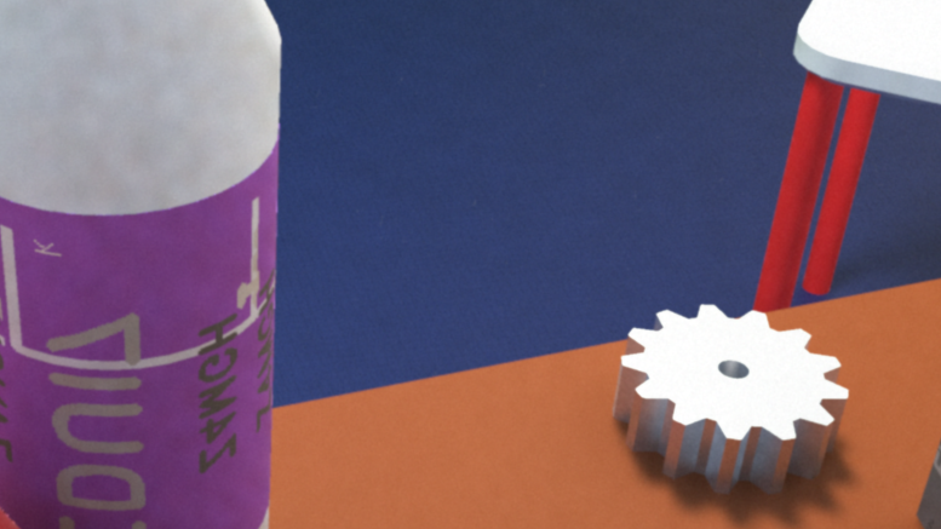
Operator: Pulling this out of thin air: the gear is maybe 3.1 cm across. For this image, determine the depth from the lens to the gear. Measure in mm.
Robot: 361 mm
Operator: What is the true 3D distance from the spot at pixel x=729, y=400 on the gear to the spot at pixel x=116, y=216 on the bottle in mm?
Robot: 164 mm
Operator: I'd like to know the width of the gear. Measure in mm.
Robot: 48 mm
